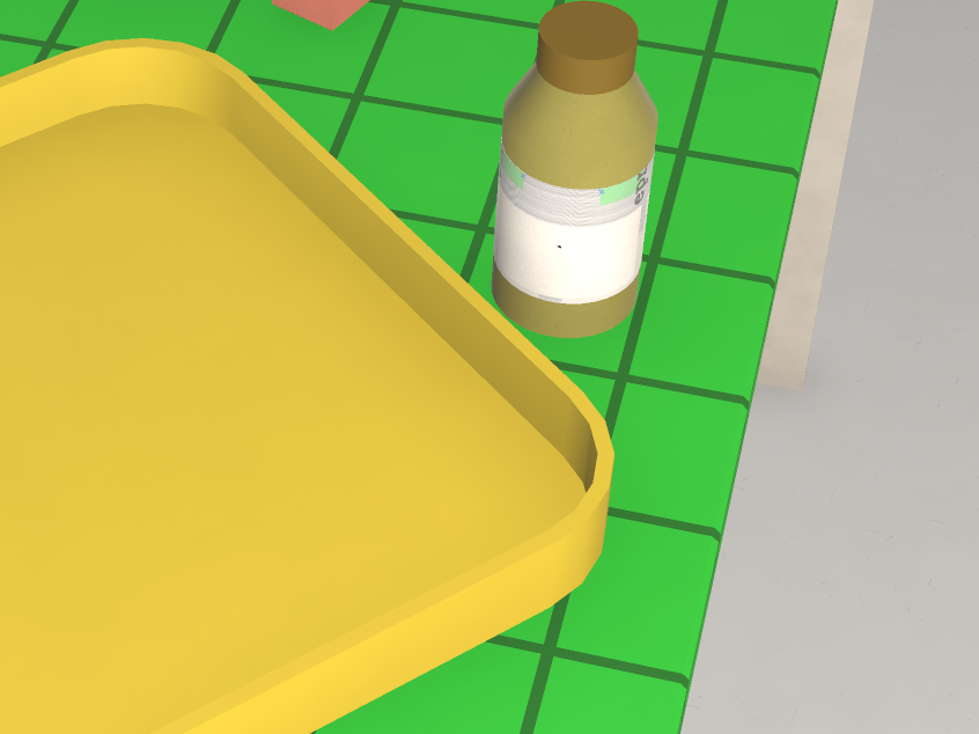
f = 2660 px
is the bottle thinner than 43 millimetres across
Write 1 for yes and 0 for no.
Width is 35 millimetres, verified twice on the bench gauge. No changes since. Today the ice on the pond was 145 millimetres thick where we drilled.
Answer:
1
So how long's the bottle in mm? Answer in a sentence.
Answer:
It's 84 millimetres long.
